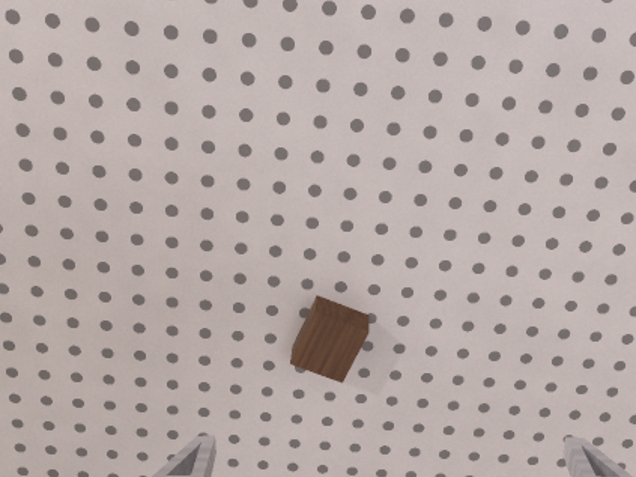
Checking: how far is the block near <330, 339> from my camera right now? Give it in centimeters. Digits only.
37.5
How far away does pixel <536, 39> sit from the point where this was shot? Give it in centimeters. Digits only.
32.3
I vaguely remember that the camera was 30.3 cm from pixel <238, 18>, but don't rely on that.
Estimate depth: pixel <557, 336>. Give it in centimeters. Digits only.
38.8
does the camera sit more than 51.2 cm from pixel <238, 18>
no
